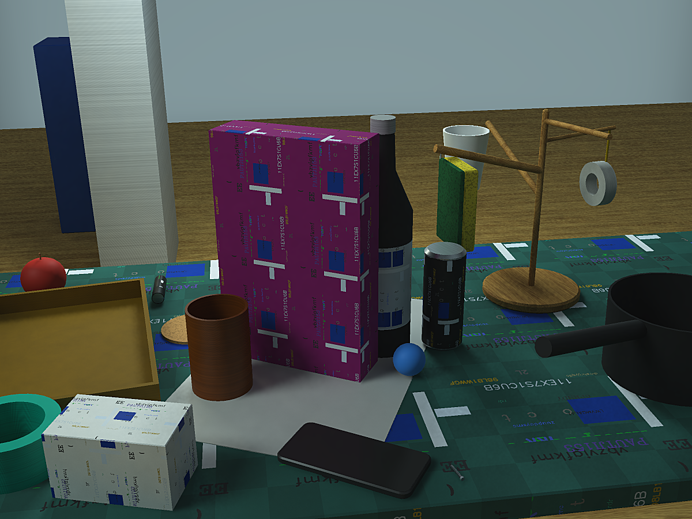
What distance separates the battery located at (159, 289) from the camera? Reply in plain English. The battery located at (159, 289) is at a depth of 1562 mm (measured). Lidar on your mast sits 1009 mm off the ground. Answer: It's 1562 mm, as stated.
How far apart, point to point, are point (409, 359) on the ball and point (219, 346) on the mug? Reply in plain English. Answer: It comes to 299 mm.
